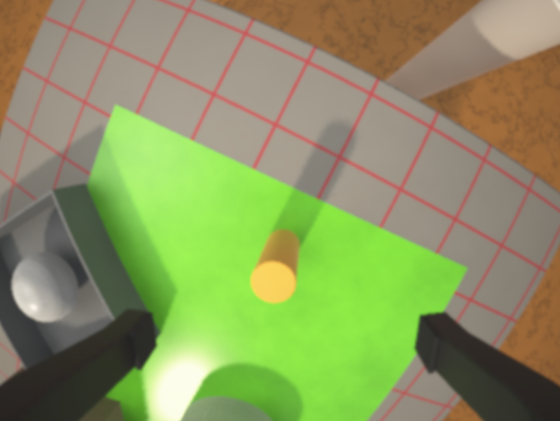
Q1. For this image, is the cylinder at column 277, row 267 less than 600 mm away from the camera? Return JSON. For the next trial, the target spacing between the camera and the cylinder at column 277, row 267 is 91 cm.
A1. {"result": true}

